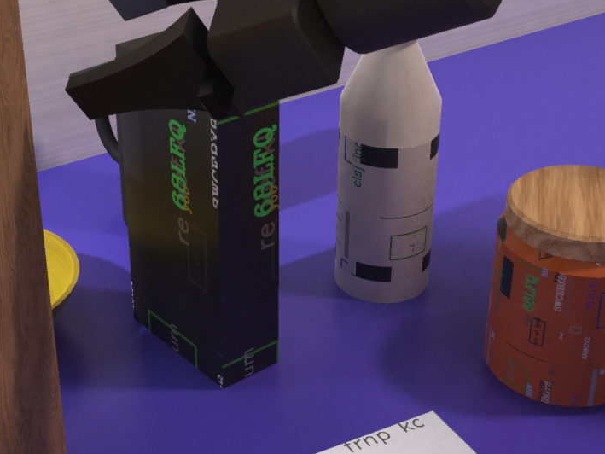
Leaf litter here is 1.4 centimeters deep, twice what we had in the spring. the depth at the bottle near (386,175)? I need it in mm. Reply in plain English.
701 mm.
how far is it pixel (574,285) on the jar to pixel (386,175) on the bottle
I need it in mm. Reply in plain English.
About 134 mm apart.
